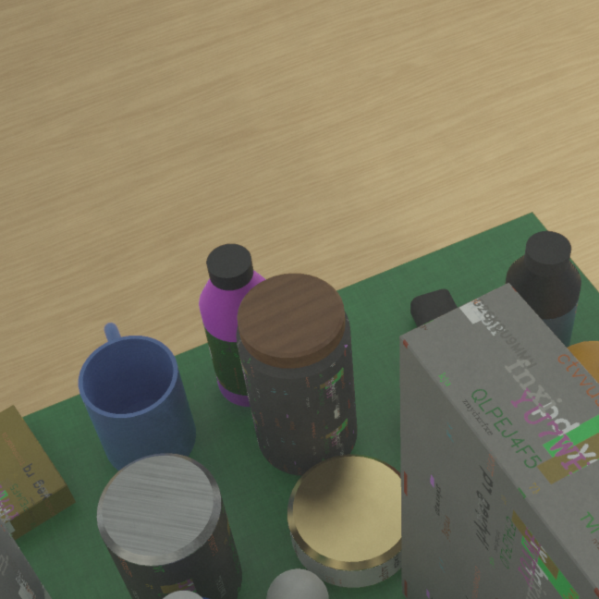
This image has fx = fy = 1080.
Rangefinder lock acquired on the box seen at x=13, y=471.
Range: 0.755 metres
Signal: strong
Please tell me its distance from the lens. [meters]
0.755 metres
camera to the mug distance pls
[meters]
0.794 metres
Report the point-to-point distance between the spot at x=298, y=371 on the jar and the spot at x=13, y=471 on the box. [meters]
0.231 metres
